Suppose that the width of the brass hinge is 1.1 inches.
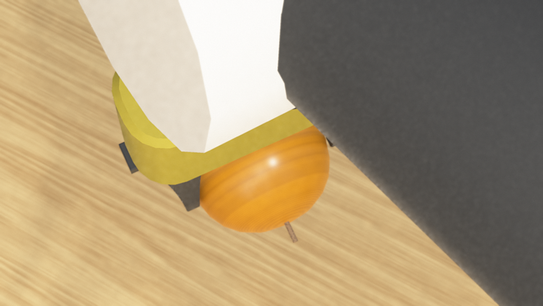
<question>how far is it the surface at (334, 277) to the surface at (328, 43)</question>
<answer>20.1 inches.</answer>
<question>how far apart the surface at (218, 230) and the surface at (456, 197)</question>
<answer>21.5 inches.</answer>
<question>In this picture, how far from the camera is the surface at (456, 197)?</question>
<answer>12.9 inches.</answer>
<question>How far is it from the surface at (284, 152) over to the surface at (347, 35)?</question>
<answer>12.9 inches.</answer>
